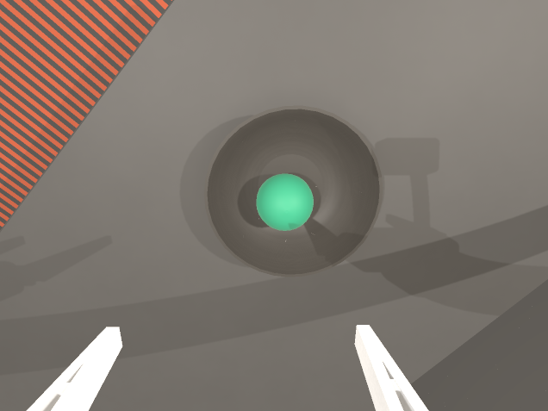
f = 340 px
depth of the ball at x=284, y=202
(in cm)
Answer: The depth is 30.9 centimeters.
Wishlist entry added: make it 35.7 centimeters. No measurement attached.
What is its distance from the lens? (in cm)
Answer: 30.9 centimeters, roughly.
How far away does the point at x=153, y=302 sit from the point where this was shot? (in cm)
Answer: The camera is 40.7 centimeters from the point at x=153, y=302.
